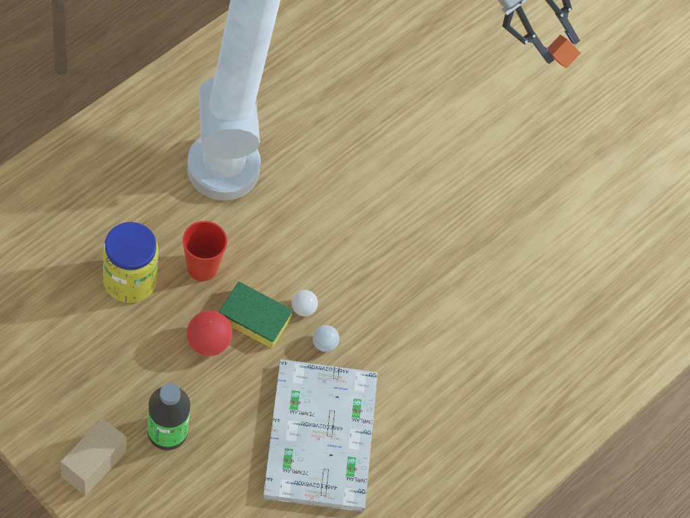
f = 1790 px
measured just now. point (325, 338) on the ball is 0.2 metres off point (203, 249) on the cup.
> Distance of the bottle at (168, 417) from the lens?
approximately 2.09 metres
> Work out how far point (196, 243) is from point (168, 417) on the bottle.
approximately 0.27 metres
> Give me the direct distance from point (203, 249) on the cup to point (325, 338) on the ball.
0.2 metres
